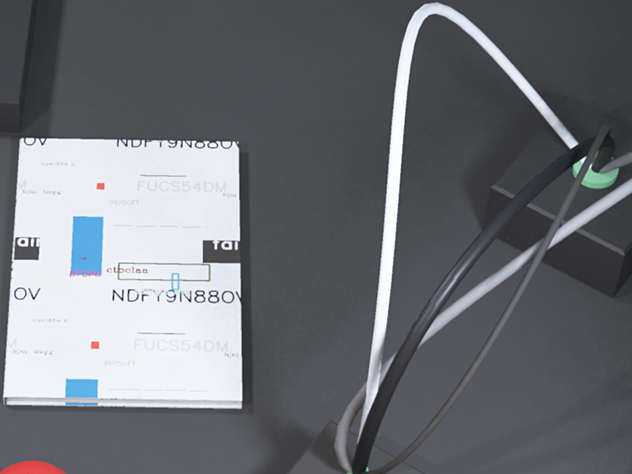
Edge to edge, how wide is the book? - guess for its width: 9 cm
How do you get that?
Distance from the camera ≈ 155.8 cm
Opposite edges: (11, 271), (239, 275)
Size in the image = √((239 - 11)² + (275 - 271)²) = 228 px
Focal length ≈ 2340 px
Actual size = distance from the camera × size in the image / focal length = 155.8 × 228 / 2340 = 15.2 cm
